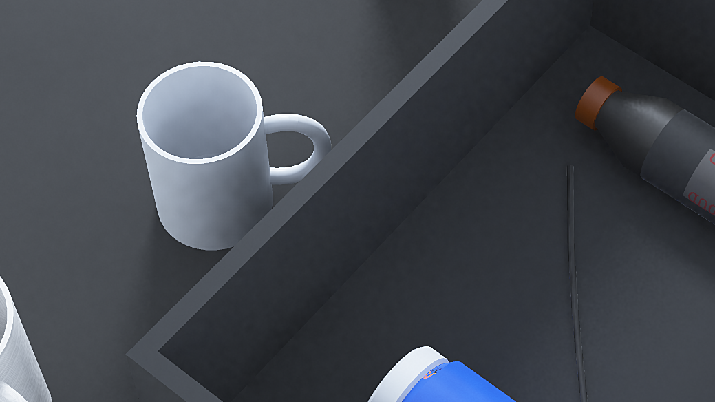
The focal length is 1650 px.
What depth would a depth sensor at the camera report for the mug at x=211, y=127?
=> 980 mm
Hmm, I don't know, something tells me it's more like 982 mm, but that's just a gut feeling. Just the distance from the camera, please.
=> 980 mm
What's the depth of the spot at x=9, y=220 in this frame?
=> 984 mm
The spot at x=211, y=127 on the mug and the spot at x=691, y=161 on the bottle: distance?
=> 281 mm
